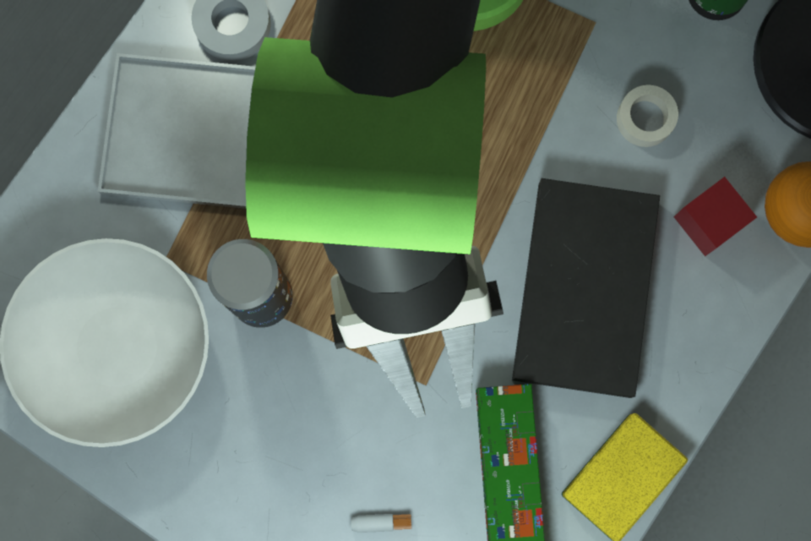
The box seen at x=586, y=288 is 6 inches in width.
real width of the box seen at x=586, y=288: 6 inches
